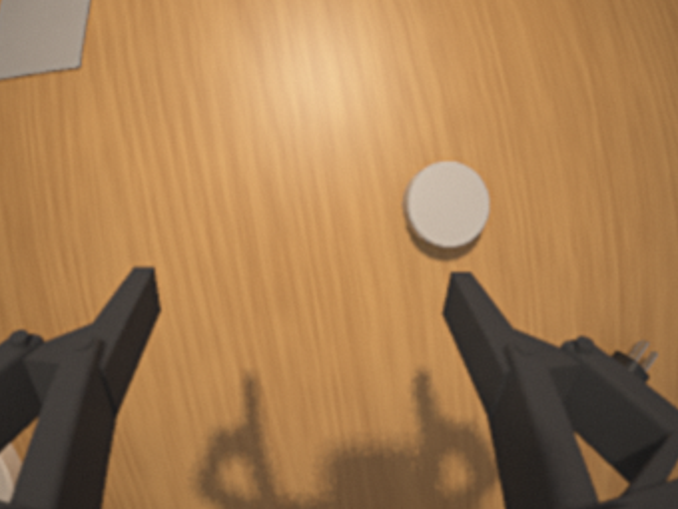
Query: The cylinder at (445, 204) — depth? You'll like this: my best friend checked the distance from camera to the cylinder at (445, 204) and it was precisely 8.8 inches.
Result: 8.8 inches.
